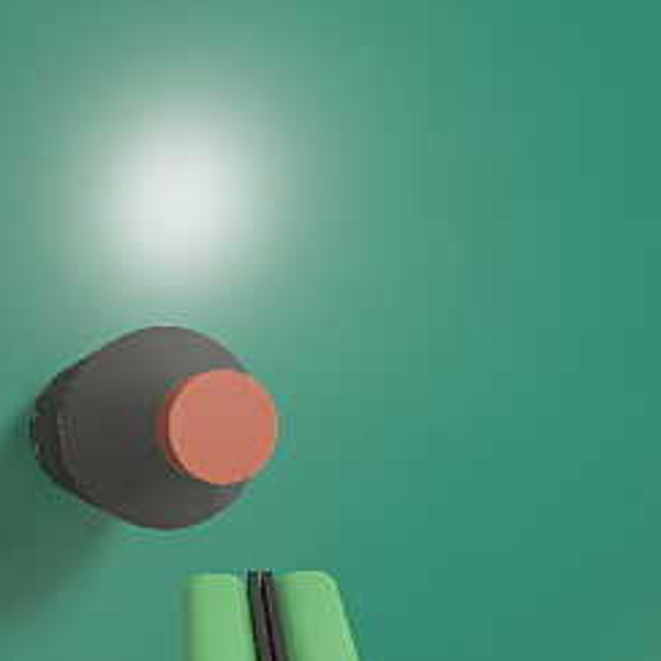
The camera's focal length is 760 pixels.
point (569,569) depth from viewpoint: 0.473 metres
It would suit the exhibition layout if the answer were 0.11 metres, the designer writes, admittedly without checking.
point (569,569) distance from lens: 0.473 metres
